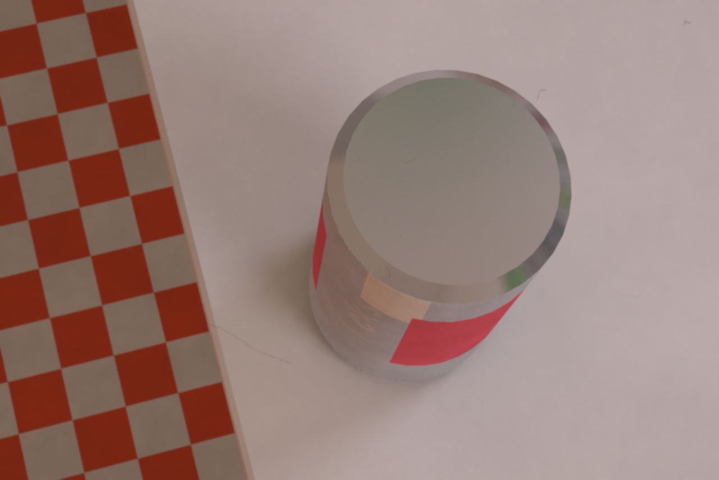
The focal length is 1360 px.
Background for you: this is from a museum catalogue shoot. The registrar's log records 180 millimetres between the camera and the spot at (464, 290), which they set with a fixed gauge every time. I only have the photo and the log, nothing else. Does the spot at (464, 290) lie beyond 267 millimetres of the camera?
Nope.
